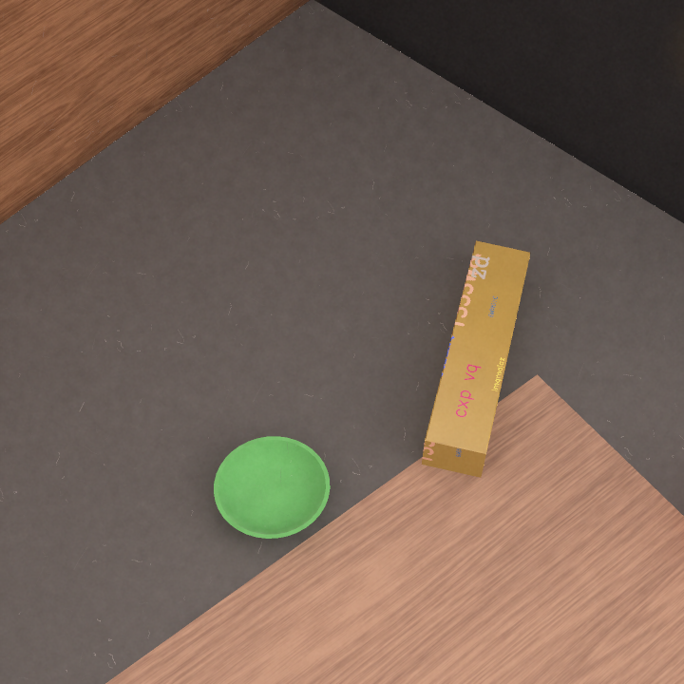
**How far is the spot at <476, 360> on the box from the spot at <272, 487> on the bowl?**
17.7 cm

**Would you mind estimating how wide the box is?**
4.4 cm

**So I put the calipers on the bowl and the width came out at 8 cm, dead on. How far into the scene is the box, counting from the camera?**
91.8 cm

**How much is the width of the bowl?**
8 cm

